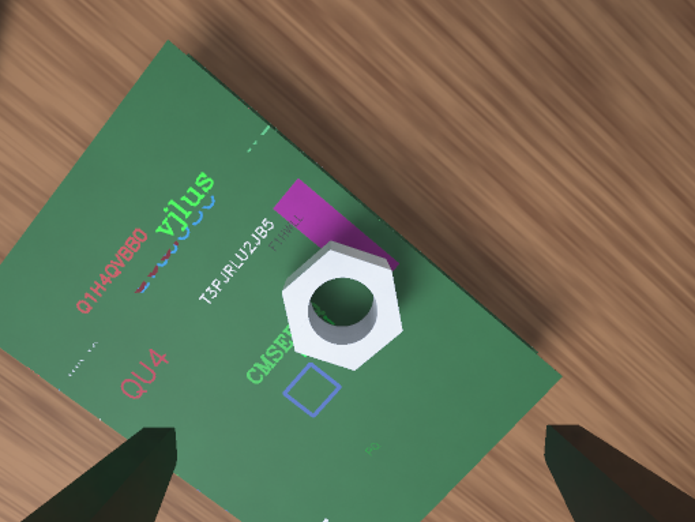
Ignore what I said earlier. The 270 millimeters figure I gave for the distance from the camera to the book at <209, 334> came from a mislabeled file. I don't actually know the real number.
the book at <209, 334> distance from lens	211 millimeters
